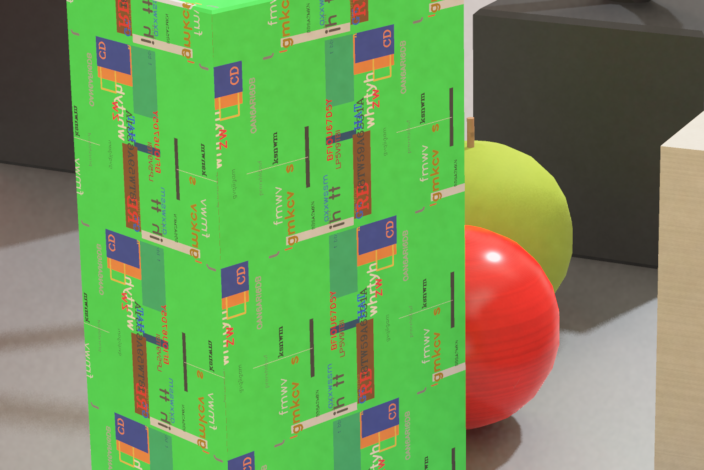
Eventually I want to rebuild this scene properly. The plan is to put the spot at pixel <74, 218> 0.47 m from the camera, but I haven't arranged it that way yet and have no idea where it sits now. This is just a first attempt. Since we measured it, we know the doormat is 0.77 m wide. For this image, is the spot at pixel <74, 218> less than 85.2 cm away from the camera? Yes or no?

No

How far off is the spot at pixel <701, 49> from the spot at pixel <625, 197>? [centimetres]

6.5

